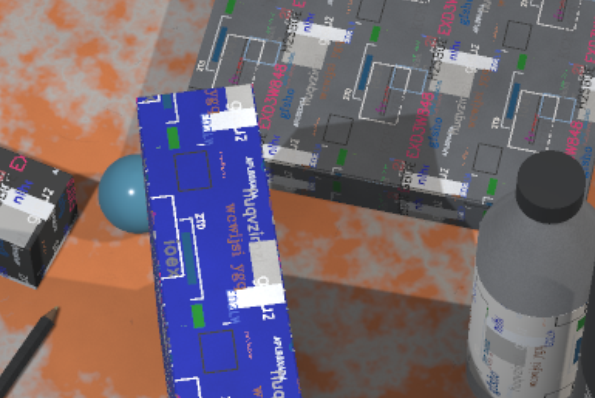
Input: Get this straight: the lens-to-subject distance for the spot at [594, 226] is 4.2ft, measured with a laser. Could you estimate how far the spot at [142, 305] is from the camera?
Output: ~4.7ft.
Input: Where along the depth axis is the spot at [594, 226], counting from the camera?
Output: 4.2ft.
